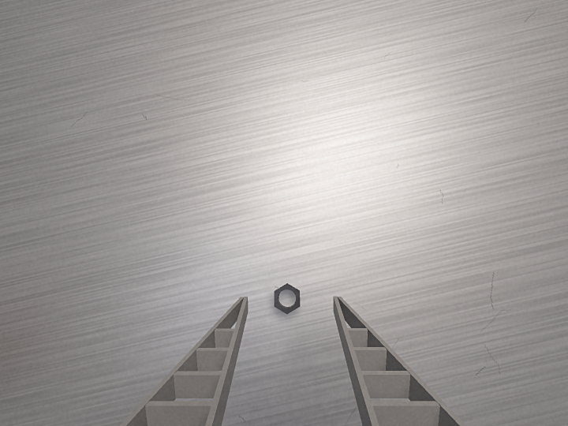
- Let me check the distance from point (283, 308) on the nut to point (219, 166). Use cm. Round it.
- about 8 centimeters
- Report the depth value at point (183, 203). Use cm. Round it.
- about 18 centimeters
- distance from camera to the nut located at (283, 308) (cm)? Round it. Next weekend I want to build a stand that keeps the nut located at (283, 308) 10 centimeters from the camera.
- about 16 centimeters
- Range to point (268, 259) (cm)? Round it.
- about 17 centimeters
